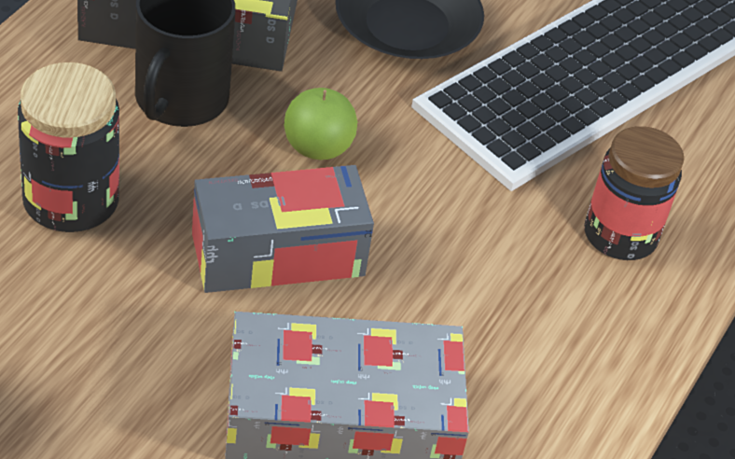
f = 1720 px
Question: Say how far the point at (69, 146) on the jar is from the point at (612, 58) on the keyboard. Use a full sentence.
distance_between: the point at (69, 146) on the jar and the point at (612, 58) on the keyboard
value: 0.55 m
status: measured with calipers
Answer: The distance from the point at (69, 146) on the jar to the point at (612, 58) on the keyboard is 0.55 m.

